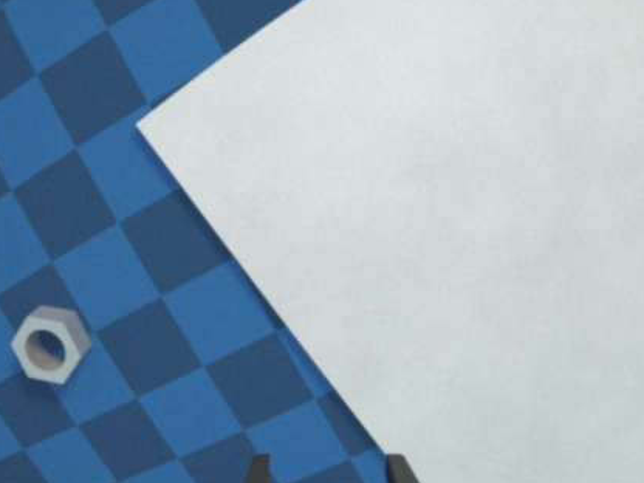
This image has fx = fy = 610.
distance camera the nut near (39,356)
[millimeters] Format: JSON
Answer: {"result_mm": 136}
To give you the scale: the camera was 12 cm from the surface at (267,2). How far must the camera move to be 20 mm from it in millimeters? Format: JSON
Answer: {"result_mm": 100}
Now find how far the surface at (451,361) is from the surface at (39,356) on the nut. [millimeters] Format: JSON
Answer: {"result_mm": 97}
